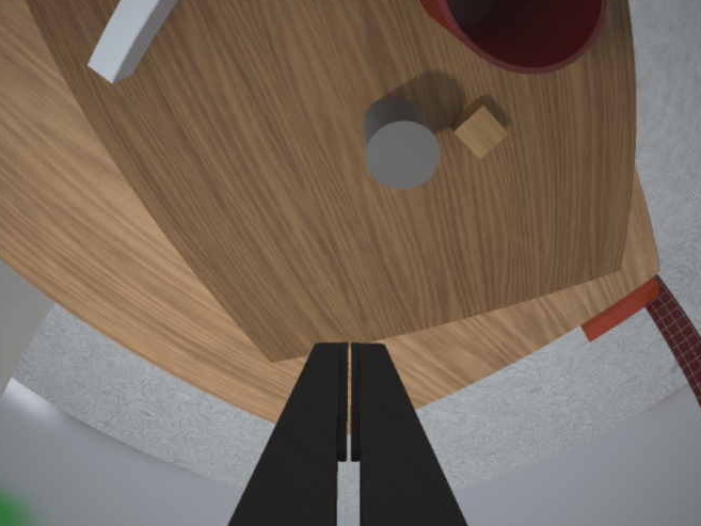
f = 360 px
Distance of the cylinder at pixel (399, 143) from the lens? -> 7.8 in.
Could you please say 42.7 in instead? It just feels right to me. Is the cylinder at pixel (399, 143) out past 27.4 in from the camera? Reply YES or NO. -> NO.
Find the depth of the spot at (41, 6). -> 6.3 in.
